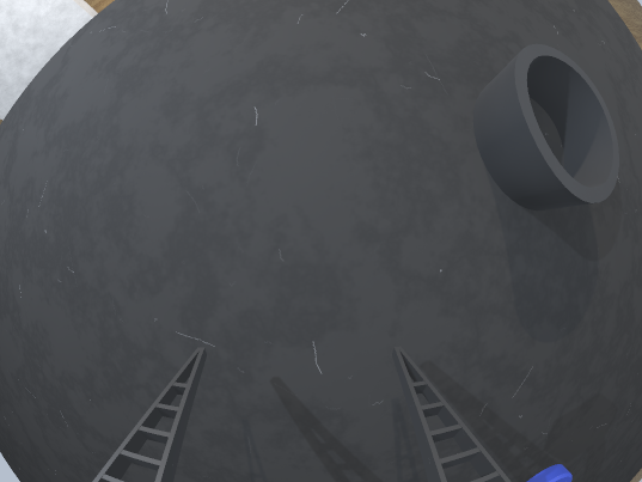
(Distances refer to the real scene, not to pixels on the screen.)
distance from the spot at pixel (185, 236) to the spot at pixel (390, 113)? 13.7 cm
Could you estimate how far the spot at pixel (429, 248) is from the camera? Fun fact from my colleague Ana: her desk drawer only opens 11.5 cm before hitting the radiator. 14.2 cm
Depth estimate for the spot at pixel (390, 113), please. 14.2 cm
